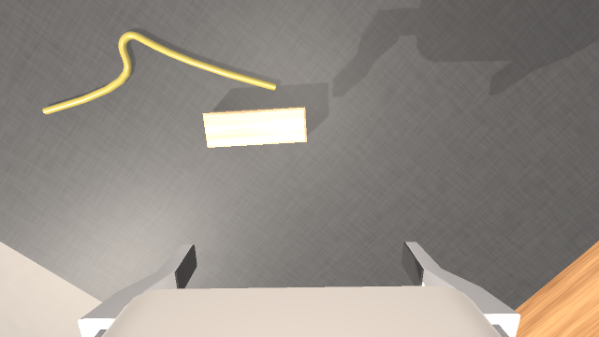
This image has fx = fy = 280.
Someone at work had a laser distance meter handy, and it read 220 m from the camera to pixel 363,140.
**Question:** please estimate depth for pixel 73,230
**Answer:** Roughly 238 millimetres from the viewpoint.

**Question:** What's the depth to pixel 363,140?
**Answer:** I think there's been a mix-up: it looks like 221 millimetres, not 220 m.

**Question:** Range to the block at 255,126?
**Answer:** 194 millimetres.

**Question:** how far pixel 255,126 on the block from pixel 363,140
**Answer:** The distance is about 85 millimetres.

